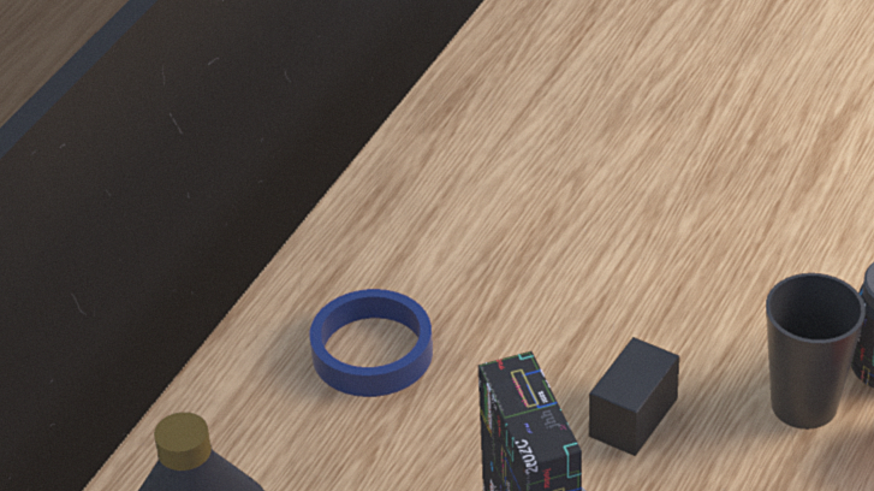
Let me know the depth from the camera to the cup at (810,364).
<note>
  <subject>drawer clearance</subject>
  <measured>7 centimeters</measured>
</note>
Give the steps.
Actual size ≈ 6.2 cm
Opposite edges: (768, 351), (854, 351)
Size in the image = 854 - 768 = 86 px
Focal length ≈ 2230 px
Depth = focal length * actual size / size in the image = 2230 * 6.2 / 86 = 160.8 cm
